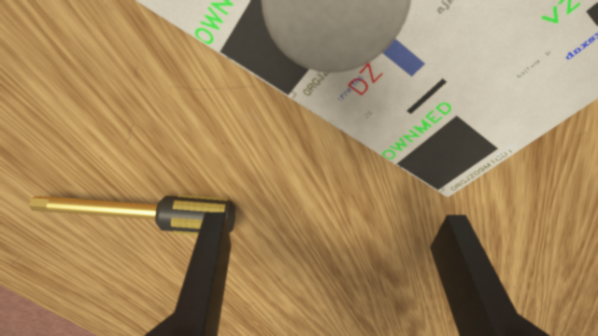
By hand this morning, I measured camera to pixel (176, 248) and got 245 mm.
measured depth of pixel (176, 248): 245 mm
